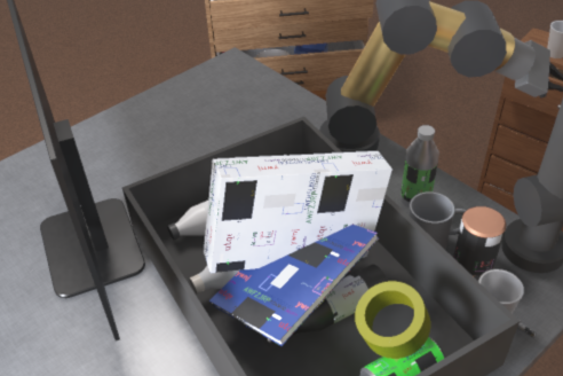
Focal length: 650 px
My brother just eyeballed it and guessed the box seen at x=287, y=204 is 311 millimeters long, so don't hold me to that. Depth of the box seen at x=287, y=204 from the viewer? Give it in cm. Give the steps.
Actual span ≈ 28.9 cm
Opposite edges: (208, 216), (380, 207)
Apparent span = √((380 − 208)² + (216 − 207)²) = 172 px
Depth = focal length × actual span / apparent span = 650 × 28.9 / 172 = 109.2 cm
